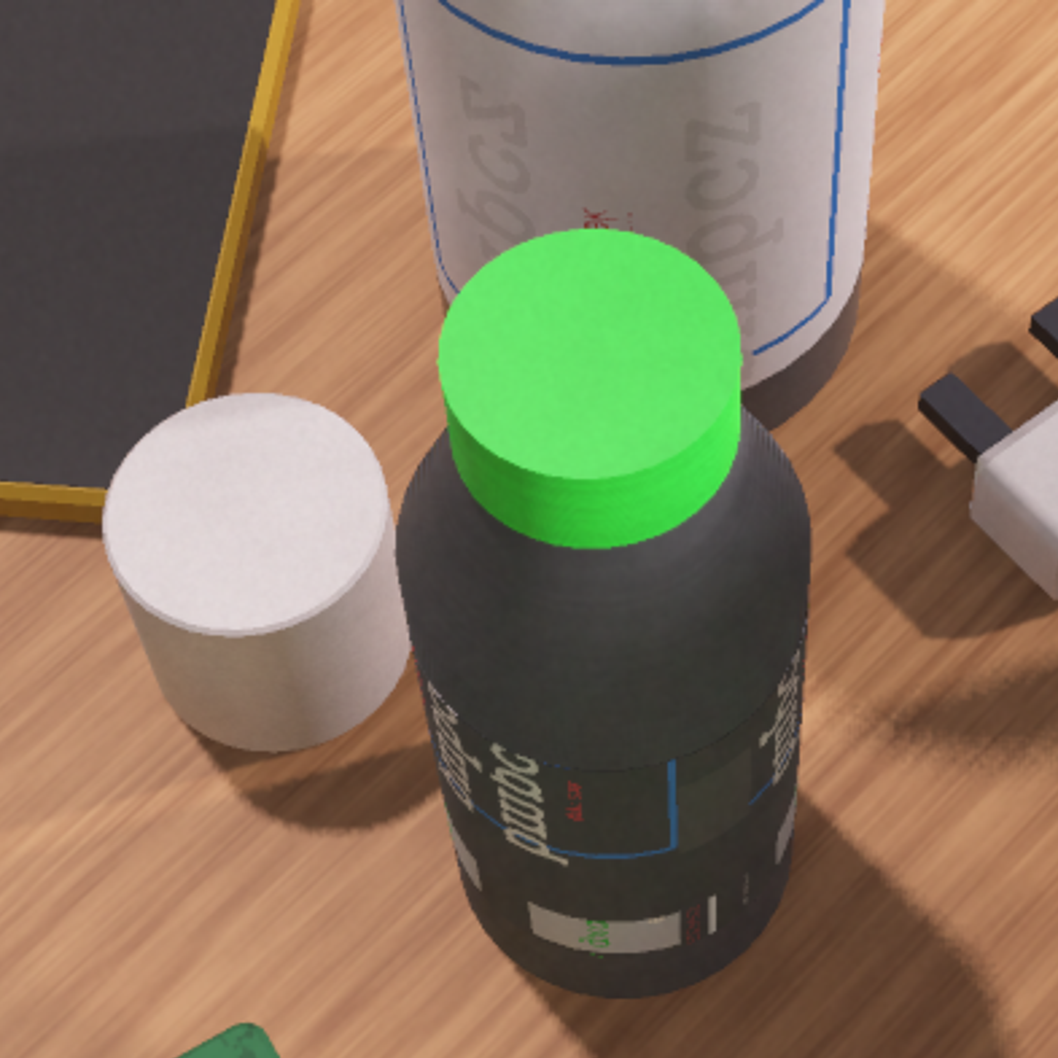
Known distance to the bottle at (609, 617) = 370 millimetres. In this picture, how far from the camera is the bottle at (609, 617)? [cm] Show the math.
Depth = 37.0 cm (as stated)
There's nothing to calculate: the depth is 37.0 cm.
